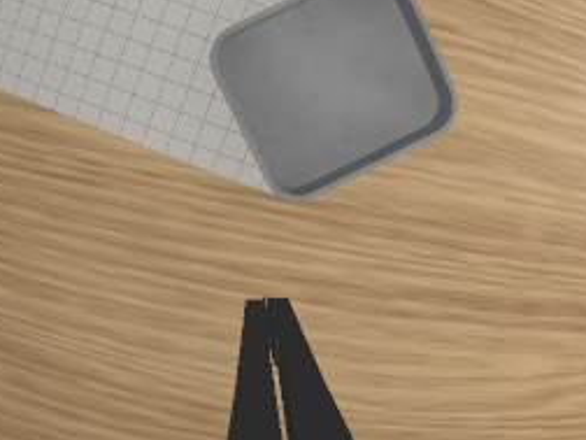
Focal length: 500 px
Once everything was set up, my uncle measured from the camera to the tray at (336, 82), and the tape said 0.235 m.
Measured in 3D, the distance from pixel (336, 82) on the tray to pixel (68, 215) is 0.154 m.
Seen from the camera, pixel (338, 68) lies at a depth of 0.233 m.
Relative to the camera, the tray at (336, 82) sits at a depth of 0.235 m.
